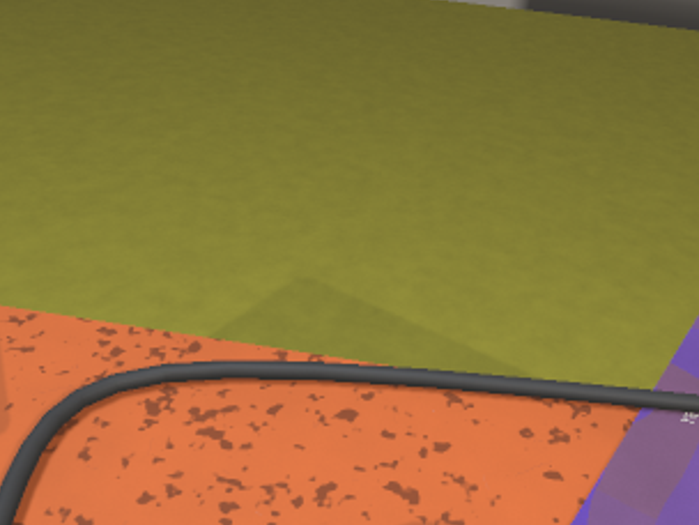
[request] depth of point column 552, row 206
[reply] 239.9cm
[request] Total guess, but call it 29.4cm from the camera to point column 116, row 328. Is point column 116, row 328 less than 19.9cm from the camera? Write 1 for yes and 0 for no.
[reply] 0
